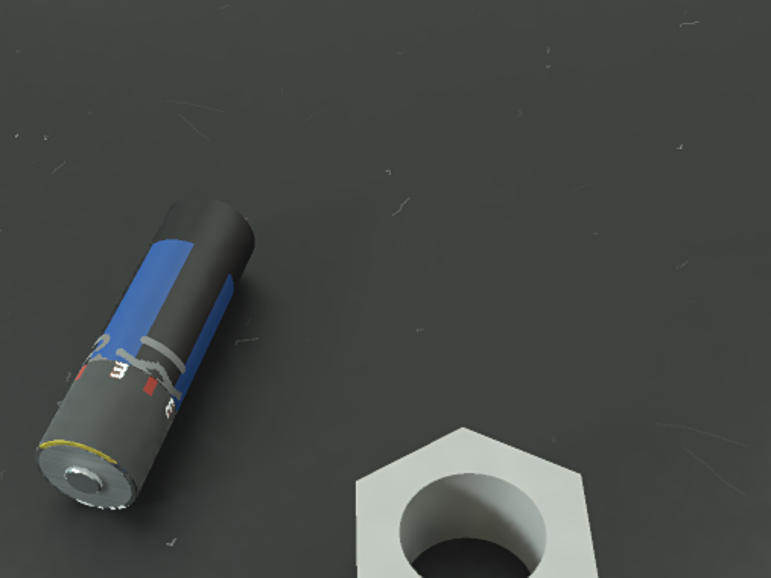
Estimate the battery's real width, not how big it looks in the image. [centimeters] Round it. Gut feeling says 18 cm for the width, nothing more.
About 2 cm.
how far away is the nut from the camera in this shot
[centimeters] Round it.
About 21 cm.
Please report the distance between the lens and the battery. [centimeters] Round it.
About 23 cm.
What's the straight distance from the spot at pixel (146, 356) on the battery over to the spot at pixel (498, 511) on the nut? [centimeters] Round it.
About 7 cm.
